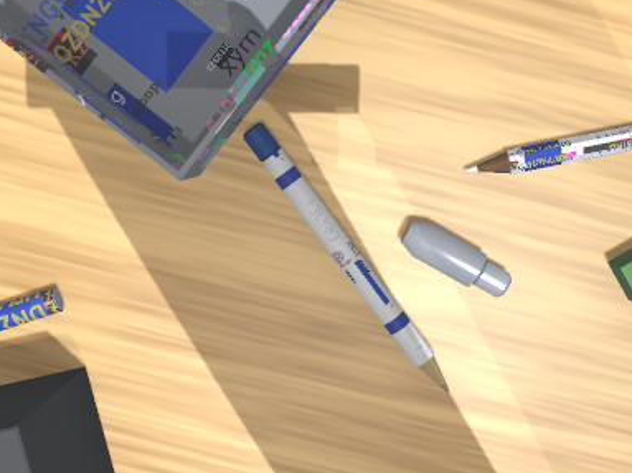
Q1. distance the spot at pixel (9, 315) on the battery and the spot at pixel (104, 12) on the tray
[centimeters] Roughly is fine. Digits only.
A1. 13

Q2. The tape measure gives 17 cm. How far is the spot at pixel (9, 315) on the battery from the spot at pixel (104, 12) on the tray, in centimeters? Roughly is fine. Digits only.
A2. 17

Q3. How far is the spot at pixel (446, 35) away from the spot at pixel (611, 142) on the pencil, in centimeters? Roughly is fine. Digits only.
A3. 10

